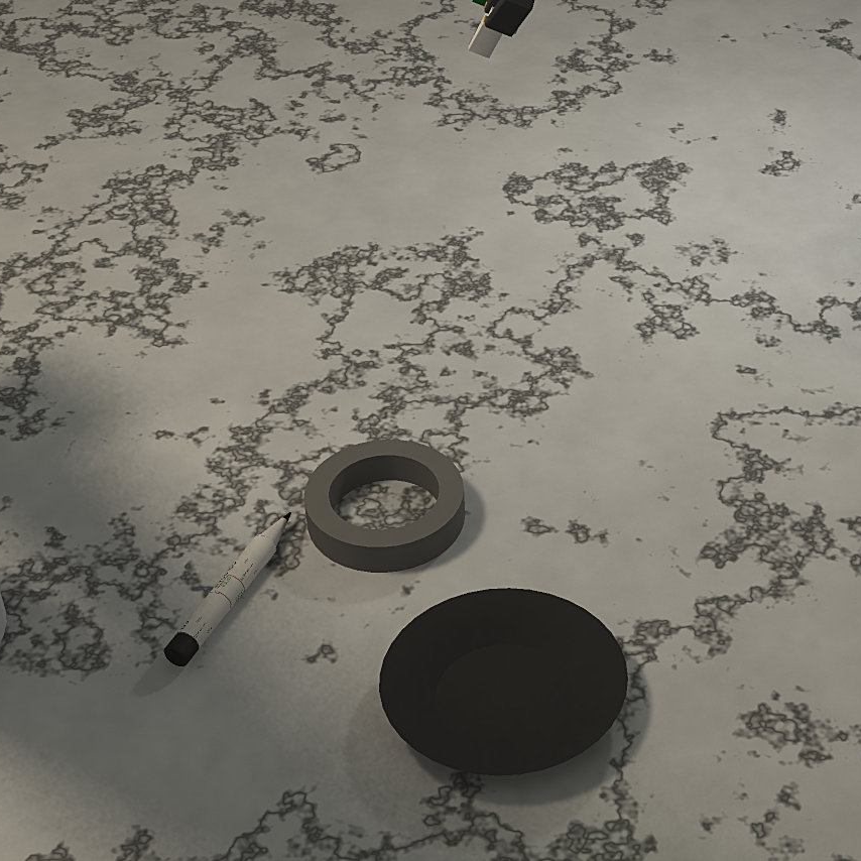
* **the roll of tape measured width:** 4.3 inches
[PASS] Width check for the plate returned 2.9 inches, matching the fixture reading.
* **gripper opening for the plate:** 2.9 inches
